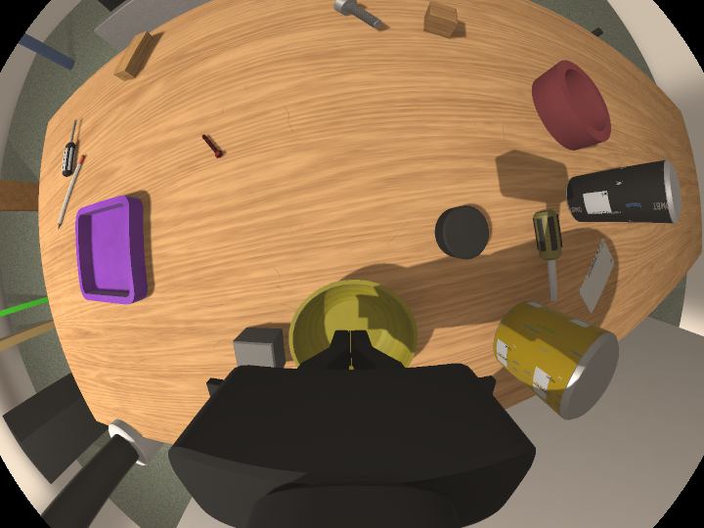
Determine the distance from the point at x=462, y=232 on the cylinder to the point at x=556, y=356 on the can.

4.7 inches.

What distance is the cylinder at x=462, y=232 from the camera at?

7 inches.

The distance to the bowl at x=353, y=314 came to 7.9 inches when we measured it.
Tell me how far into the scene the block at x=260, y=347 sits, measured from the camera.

6.7 inches.

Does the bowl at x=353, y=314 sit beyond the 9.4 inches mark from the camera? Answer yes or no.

No.

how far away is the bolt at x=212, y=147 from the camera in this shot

7 inches.

